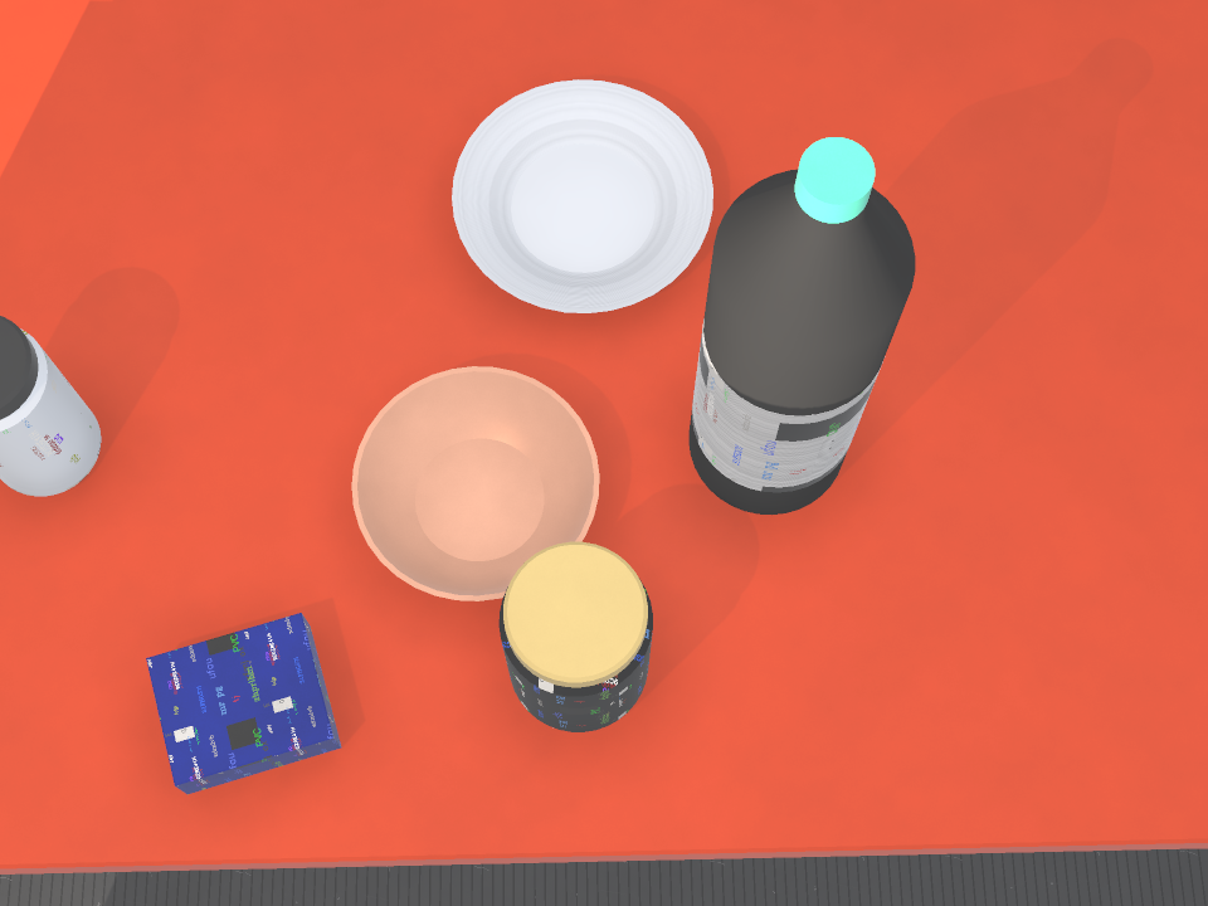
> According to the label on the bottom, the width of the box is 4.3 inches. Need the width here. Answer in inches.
4.3 inches
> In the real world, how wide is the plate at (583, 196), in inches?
around 7.6 inches
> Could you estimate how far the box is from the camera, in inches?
around 45.2 inches
